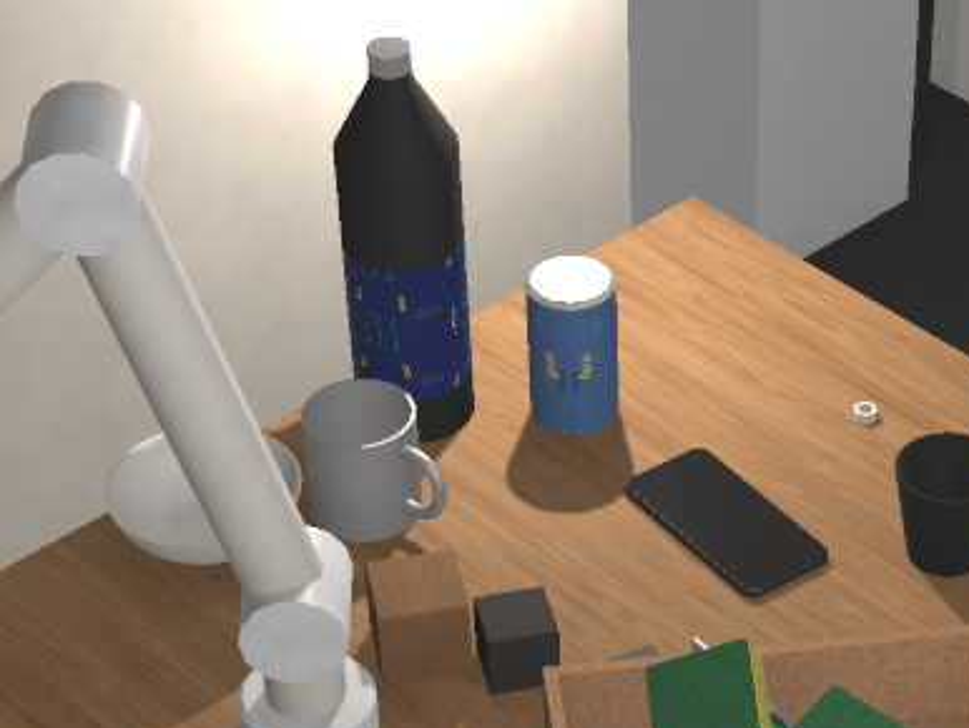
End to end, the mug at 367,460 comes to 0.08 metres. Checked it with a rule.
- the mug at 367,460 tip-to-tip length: 0.08 metres
